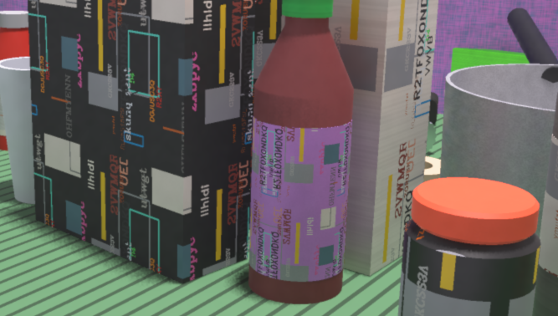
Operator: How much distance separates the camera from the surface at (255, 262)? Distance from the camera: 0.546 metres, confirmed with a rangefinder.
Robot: 0.546 metres.
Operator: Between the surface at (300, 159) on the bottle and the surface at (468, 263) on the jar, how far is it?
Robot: 0.142 metres.
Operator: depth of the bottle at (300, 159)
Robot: 0.513 metres.
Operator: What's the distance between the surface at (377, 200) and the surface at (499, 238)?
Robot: 0.175 metres.
